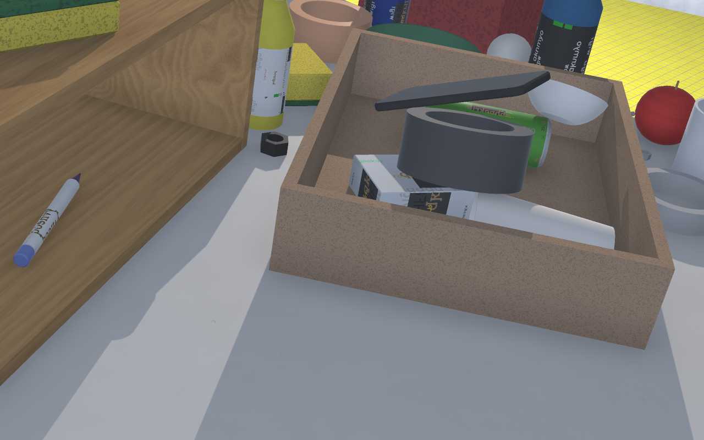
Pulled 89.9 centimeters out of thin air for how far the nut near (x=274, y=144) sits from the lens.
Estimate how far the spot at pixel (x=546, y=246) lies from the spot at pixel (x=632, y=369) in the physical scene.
Approx. 11.4 centimeters.
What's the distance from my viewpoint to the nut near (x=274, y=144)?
Approx. 96 centimeters.
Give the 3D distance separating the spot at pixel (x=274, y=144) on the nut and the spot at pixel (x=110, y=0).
Approx. 30.8 centimeters.
